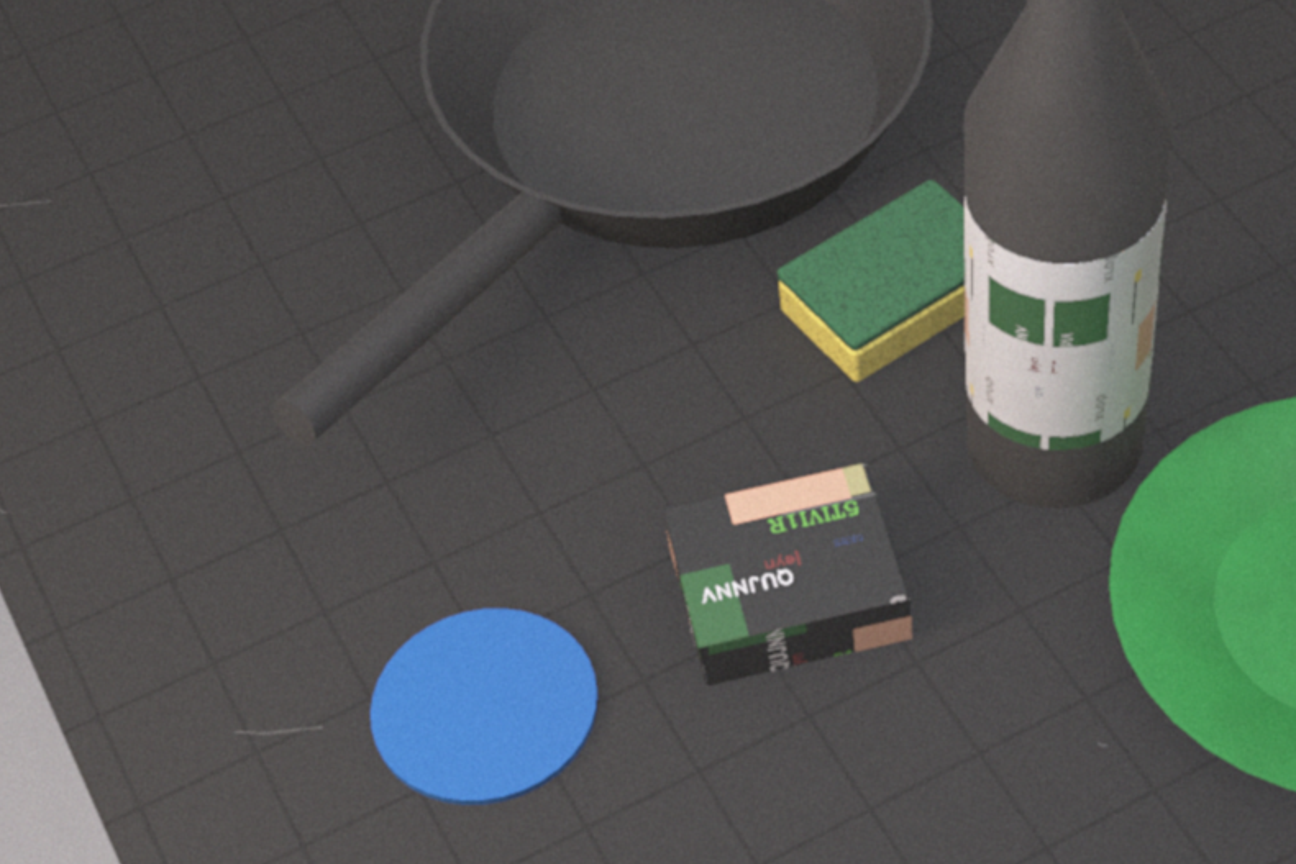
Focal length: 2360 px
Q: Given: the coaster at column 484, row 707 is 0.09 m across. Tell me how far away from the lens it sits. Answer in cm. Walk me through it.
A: Actual size ≈ 9.0 cm (as stated)
Endpoints: (373, 706), (596, 706)
Size in pixels = 596 - 373 = 223 px
Depth = focal length * actual size / size in pixels = 2360 * 9.0 / 223 = 95.2 cm
